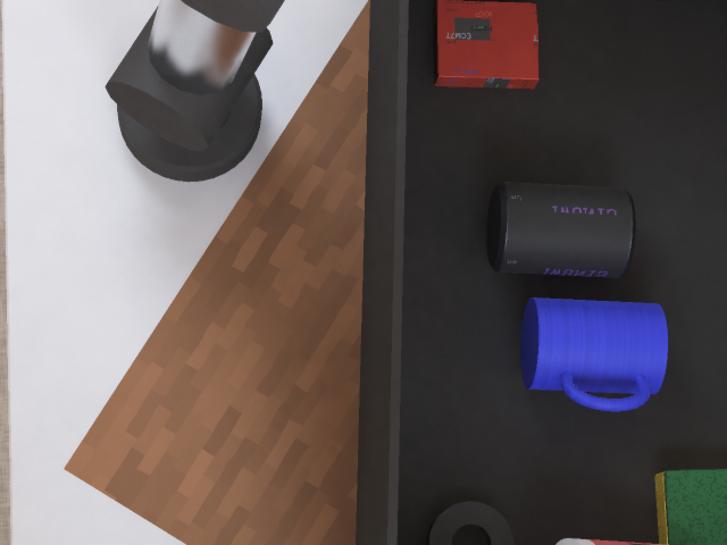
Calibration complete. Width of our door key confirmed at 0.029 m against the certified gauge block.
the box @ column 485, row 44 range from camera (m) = 1.4
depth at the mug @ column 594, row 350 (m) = 1.3
